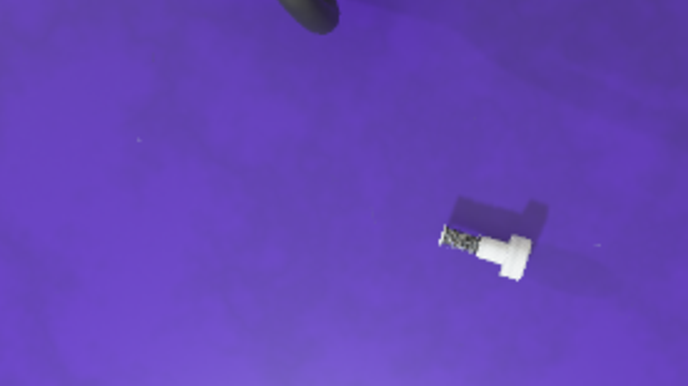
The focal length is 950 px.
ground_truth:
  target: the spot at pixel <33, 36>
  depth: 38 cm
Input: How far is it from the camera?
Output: 38 cm
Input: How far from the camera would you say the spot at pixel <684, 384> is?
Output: 34.5 cm
